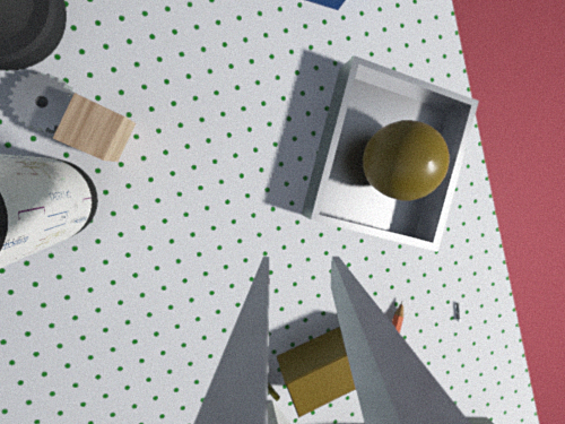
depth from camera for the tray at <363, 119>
~297 millimetres

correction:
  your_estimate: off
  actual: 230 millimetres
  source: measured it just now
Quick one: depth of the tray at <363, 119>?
230 millimetres

